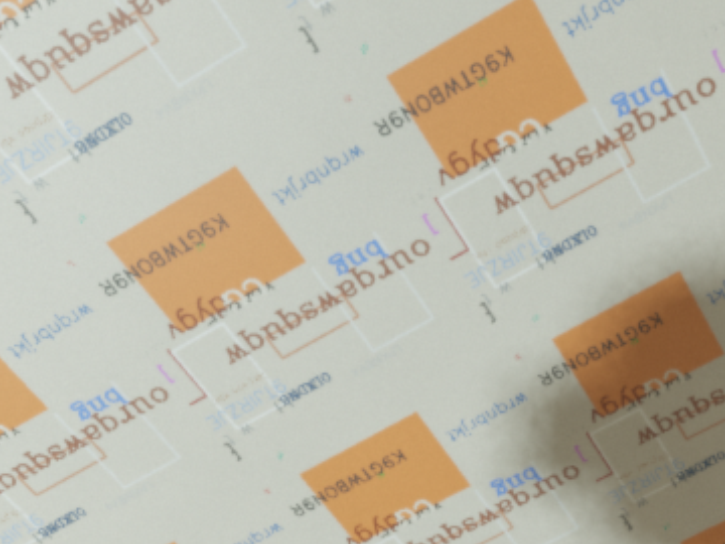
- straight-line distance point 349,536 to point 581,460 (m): 0.04
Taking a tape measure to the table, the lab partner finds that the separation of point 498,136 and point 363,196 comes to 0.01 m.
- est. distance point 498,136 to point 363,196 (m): 0.01
